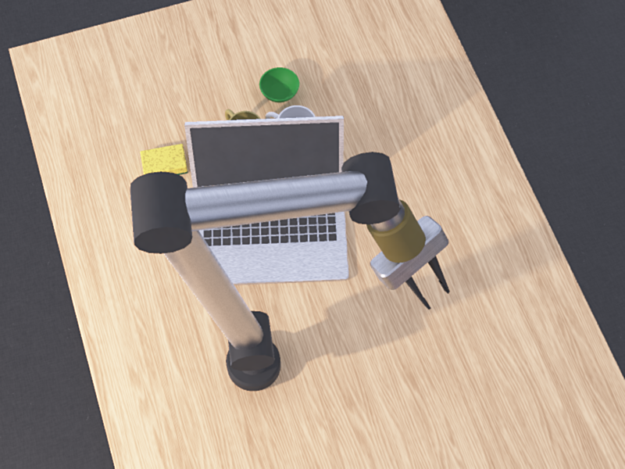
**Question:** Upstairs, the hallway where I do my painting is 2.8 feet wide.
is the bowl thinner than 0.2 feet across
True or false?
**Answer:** false

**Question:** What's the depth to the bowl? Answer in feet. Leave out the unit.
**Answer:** 7.5

